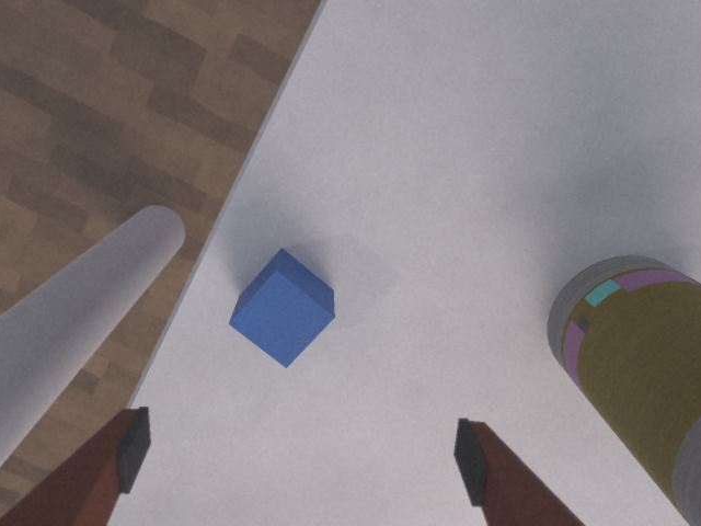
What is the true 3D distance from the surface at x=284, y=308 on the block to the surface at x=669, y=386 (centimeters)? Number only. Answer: 12.2
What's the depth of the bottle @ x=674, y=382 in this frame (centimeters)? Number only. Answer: 16.8
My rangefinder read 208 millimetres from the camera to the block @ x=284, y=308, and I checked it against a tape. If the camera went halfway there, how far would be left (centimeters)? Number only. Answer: 10.4
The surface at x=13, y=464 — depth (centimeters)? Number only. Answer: 107.2
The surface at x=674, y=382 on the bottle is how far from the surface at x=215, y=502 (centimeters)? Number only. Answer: 20.2
